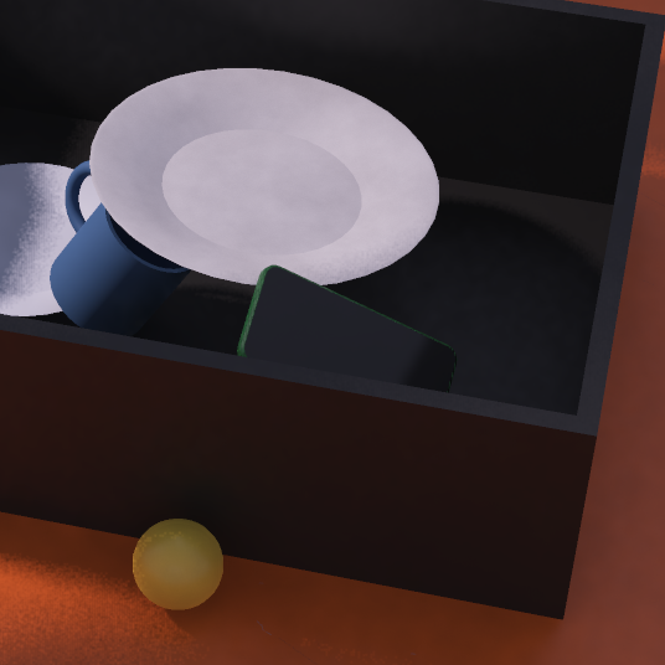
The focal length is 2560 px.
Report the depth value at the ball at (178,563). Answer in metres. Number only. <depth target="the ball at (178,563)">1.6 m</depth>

1.6

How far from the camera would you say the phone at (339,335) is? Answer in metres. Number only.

1.66

